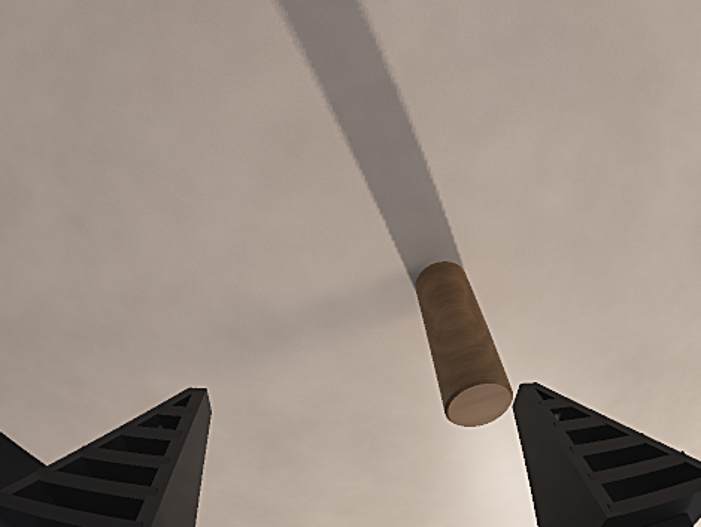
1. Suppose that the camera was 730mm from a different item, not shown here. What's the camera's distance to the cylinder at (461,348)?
159mm
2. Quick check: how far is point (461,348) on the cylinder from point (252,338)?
107mm
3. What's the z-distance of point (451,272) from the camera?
198mm
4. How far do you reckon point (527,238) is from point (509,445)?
151mm
